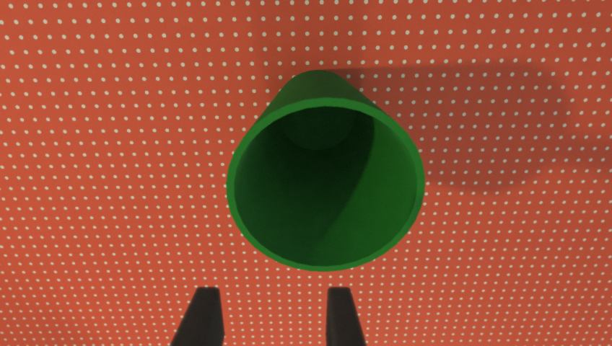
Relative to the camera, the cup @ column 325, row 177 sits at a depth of 21.8 centimetres.
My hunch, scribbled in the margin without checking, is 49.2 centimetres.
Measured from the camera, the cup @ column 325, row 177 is 21.8 centimetres away.
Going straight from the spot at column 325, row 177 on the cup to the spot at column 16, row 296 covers 27.6 centimetres.
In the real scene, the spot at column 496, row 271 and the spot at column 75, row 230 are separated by 31.8 centimetres, point to point.
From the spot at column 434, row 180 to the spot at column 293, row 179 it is 10.7 centimetres.
